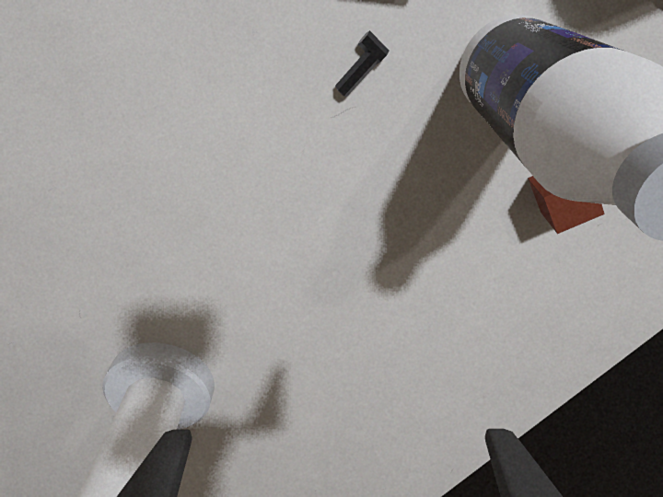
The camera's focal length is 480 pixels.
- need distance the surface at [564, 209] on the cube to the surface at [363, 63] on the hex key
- around 15.1 cm
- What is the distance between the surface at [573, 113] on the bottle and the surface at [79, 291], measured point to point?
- around 35.5 cm
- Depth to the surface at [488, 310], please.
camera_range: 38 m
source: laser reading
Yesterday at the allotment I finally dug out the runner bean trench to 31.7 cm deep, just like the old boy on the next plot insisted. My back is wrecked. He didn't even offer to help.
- 38 m can't be right. It looks like about 38 cm.
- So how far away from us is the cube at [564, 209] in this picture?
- around 29.9 cm
